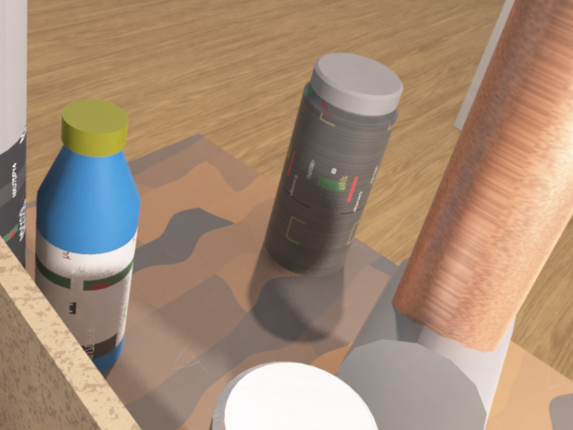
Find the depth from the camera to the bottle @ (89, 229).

The distance from the camera to the bottle @ (89, 229) is 348 millimetres.

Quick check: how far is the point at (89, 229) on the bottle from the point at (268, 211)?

Taking depth into account, the point at (89, 229) on the bottle and the point at (268, 211) are 242 millimetres apart.

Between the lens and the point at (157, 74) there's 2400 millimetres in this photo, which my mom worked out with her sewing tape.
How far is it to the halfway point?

That would be 1200 millimetres.

